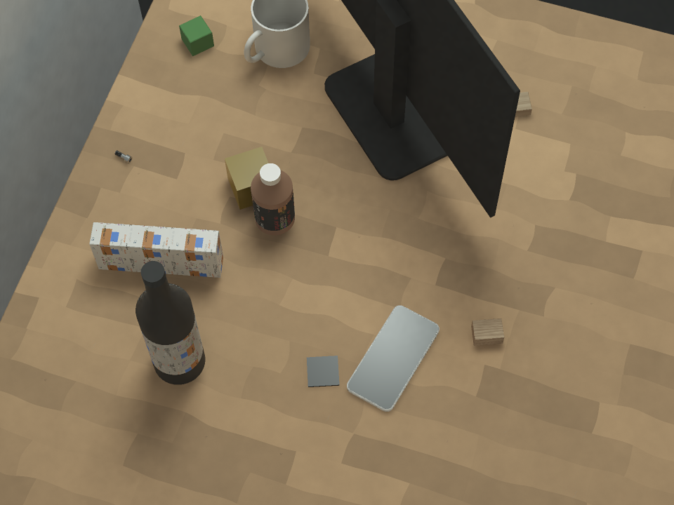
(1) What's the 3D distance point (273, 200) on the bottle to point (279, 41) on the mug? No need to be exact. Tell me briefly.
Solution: From point (273, 200) on the bottle to point (279, 41) on the mug it is 0.3 metres.
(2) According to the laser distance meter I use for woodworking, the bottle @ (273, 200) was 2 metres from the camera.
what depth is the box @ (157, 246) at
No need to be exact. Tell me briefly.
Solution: The distance between the lens and the box @ (157, 246) is 2 metres.
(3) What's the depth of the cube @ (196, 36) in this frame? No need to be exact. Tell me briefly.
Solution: The camera sees the cube @ (196, 36) at a depth of 2.2 metres.
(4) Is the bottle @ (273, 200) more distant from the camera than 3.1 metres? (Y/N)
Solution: N
